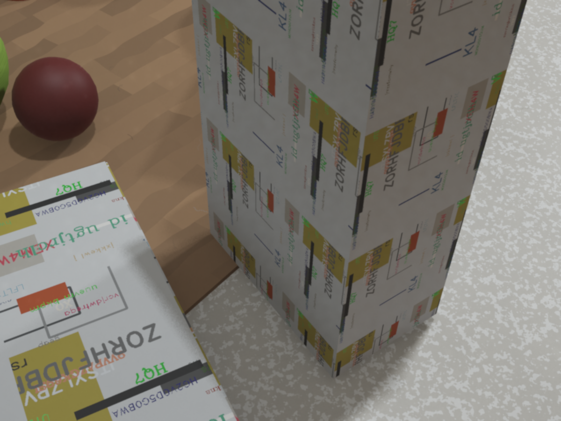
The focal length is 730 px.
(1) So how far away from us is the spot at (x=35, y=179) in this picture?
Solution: ~14.9 inches
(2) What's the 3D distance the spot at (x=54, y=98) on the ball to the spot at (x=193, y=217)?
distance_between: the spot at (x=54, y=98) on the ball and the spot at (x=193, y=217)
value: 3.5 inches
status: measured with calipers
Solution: 3.5 inches
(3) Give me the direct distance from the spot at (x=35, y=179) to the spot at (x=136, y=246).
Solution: ~3.4 inches
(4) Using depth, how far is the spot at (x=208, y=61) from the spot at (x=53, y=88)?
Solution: ~4.9 inches
